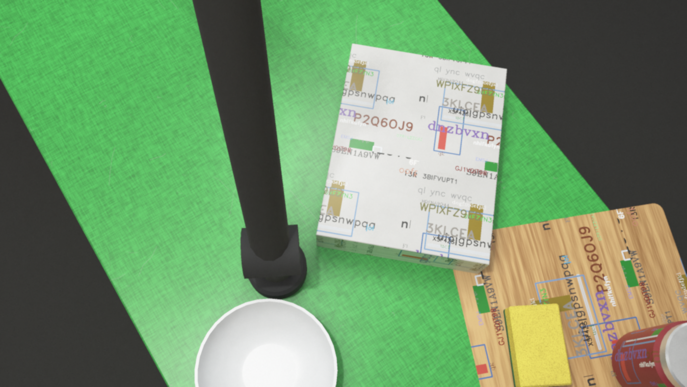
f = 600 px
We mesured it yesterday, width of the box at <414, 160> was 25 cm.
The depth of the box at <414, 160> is 91 cm.
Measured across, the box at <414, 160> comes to 25 cm.
